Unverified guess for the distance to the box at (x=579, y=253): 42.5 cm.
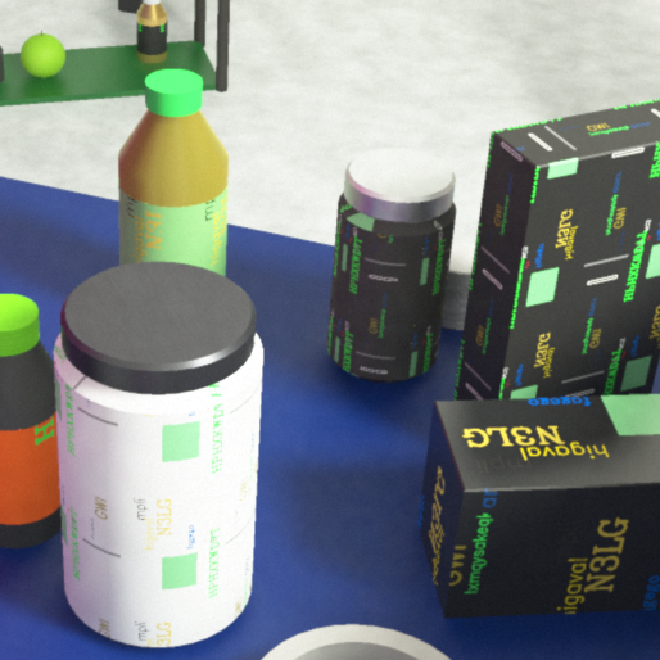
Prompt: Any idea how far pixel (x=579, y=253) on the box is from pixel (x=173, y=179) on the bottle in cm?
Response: 21.6

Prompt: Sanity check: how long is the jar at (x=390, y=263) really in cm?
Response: 12.4

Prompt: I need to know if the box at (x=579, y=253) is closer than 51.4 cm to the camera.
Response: no

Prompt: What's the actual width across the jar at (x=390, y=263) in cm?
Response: 5.9

